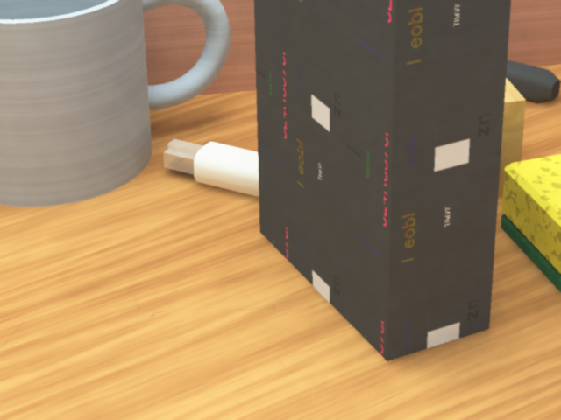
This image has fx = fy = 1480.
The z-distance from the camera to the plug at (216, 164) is 56.7 cm.
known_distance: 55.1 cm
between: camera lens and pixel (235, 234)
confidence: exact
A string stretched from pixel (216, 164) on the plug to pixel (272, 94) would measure 7.2 cm.
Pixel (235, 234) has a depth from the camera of 55.1 cm.
